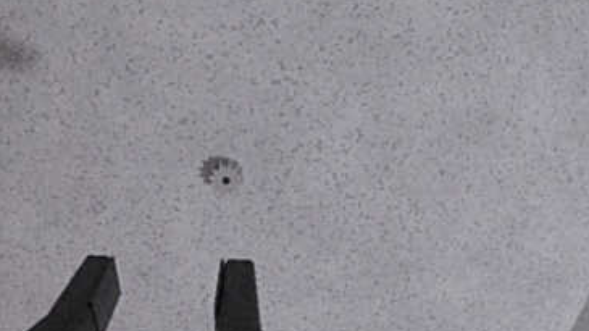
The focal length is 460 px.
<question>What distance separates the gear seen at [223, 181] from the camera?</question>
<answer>Close to 12.6 in.</answer>
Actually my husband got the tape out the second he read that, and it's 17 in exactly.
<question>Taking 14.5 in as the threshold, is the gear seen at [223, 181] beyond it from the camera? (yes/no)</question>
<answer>yes</answer>
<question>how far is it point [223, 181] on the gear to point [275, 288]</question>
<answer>It comes to 5.8 in.</answer>
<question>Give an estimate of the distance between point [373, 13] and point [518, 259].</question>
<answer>I get 13.5 in.</answer>
